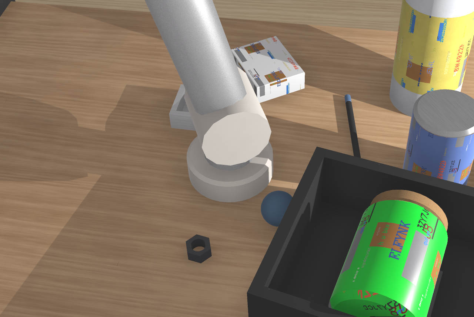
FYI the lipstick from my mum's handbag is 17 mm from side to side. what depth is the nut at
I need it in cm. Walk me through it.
Actual size ≈ 2.5 cm
Endpoints: (187, 250), (210, 246)
Apparent size = √((210 − 187)² + (250 − 246)²) = 23 px
Focal length ≈ 730 px
Distance = focal length × actual size / apparent size = 730 × 2.5 / 23 = 79.3 cm
